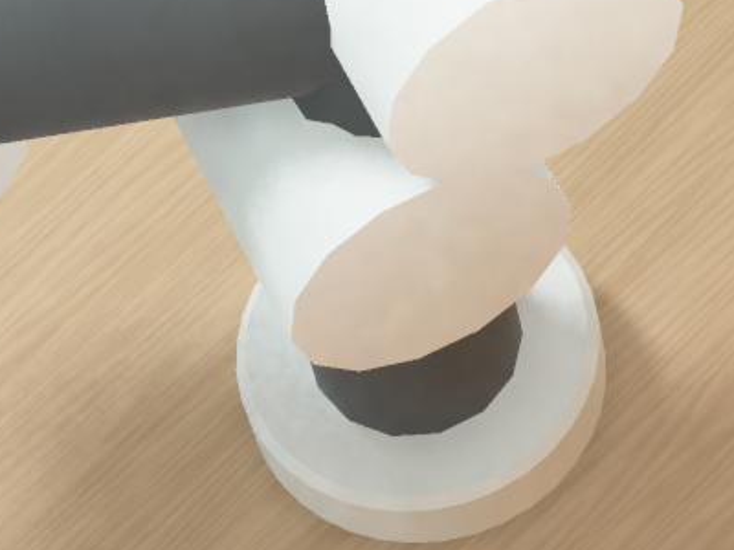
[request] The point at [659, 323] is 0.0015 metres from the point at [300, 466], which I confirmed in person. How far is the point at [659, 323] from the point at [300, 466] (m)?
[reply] 0.0015 metres can't be right. It looks like about 0.15 metres.
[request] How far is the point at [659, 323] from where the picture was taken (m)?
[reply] 1.48 metres
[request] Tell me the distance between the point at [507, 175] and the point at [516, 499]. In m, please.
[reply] 0.2 metres
